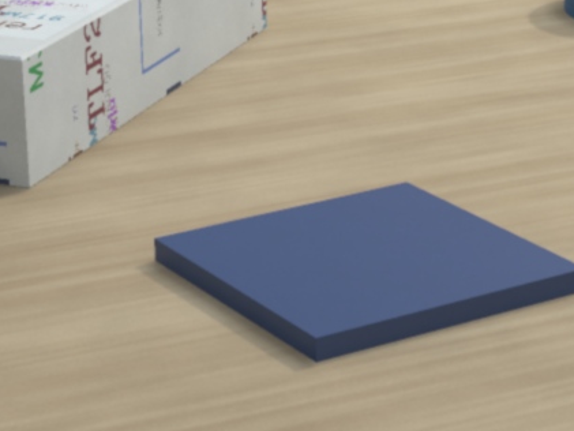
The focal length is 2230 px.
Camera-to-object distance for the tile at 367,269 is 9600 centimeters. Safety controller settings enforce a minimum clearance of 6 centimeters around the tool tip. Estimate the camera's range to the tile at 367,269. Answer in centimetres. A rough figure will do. Roughly 54 centimeters. The 9600 centimeters figure must have the wrong number or unit.
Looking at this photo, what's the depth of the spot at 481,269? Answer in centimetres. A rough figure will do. 53 centimeters.
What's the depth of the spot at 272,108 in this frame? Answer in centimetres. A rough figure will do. 68 centimeters.
